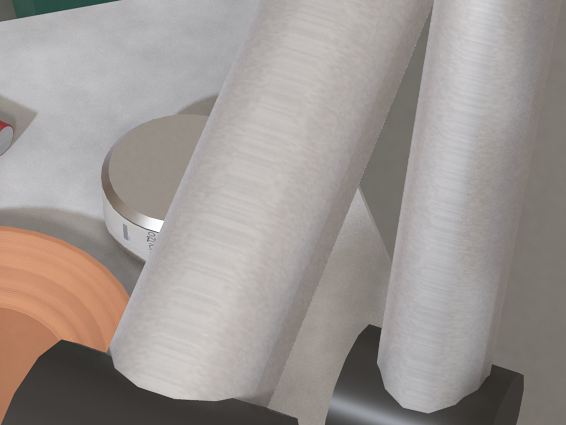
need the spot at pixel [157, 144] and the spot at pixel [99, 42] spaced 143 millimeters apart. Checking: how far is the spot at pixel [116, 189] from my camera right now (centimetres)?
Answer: 114.6 cm
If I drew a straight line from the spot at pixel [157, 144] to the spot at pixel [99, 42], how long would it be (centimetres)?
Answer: 12.7 cm
